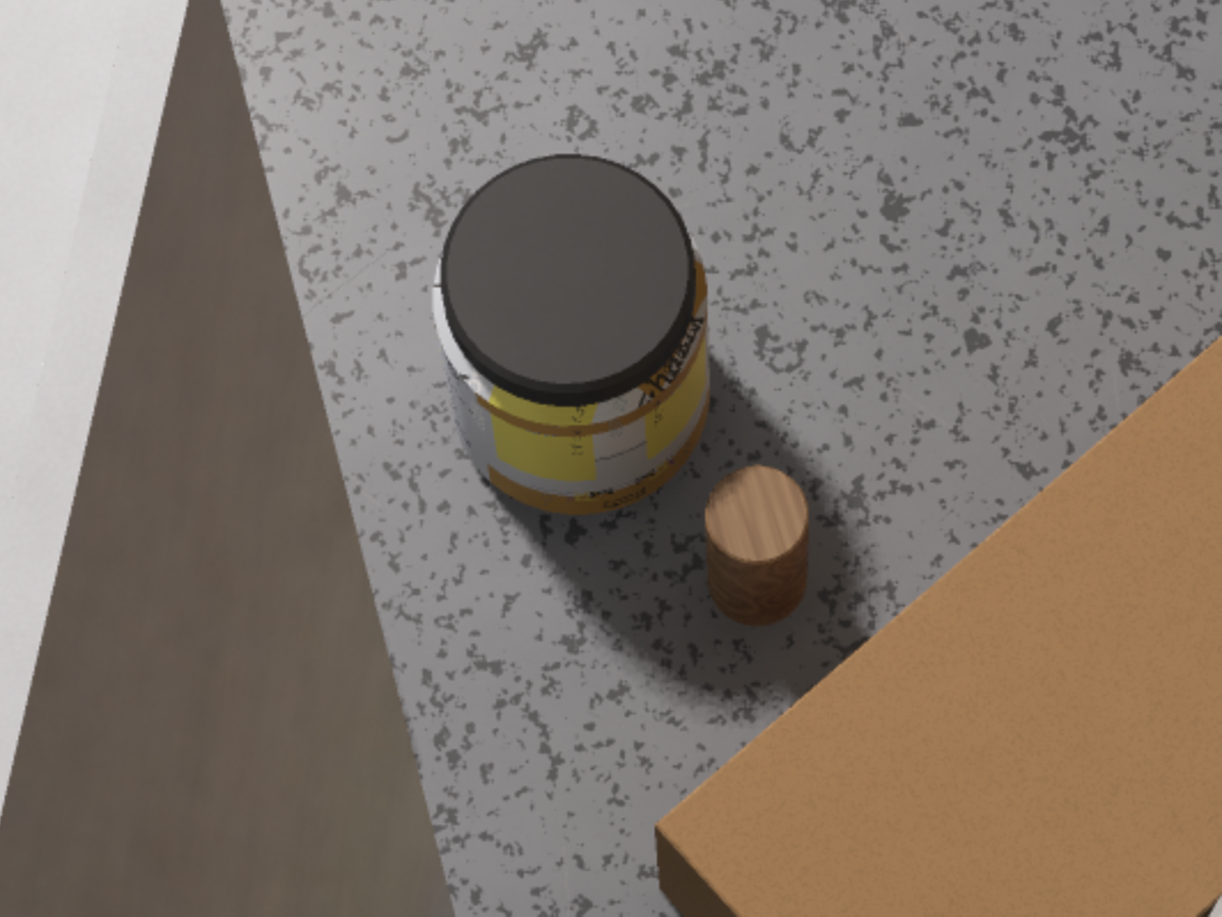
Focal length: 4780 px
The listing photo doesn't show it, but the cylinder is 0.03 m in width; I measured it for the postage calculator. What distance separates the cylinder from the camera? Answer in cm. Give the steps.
Physical size = 3.0 cm (your figure)
Edge pixels: (706, 545), (807, 545)
Apparent size = 807 - 706 = 101 px
Distance from the camera = focal length * physical size / apparent size = 4780 * 3.0 / 101 = 142.0 cm
